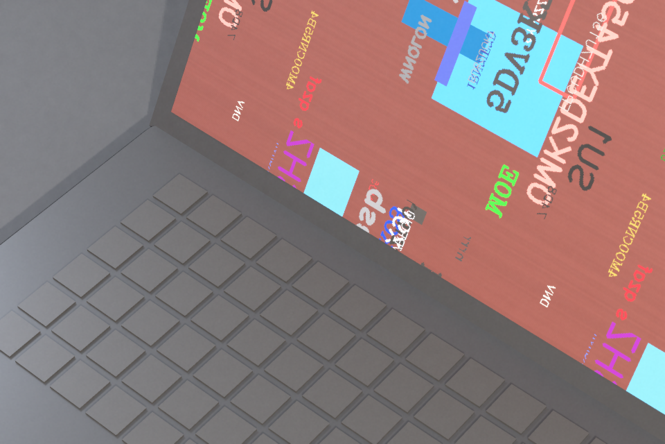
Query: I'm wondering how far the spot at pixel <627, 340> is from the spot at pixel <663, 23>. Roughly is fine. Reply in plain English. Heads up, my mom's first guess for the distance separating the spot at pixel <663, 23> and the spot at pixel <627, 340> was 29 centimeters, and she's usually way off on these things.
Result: The spot at pixel <663, 23> and the spot at pixel <627, 340> are 12 centimeters apart.
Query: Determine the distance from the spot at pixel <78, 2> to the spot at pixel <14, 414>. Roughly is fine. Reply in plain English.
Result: Measured point to point, the spot at pixel <78, 2> and the spot at pixel <14, 414> are 25 centimeters apart.
